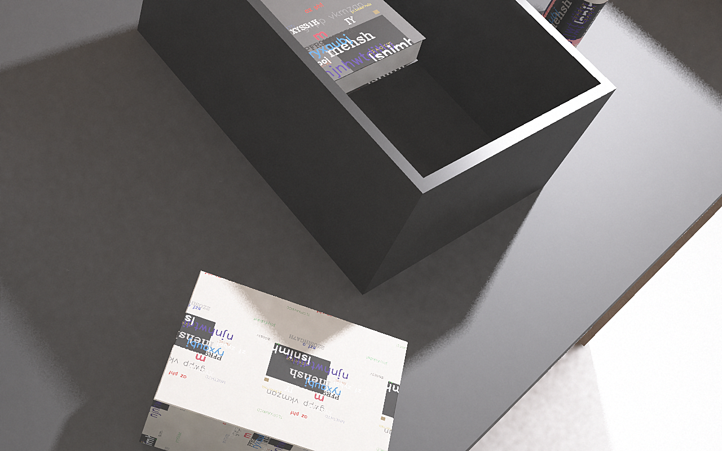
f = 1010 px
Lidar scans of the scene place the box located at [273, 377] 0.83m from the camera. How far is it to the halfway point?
0.415m.
